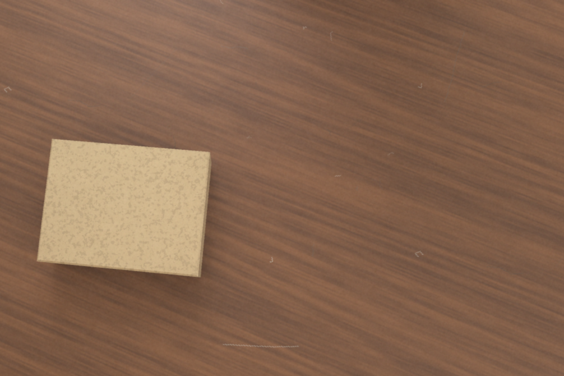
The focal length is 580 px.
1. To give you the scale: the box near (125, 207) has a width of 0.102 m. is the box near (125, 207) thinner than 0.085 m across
No
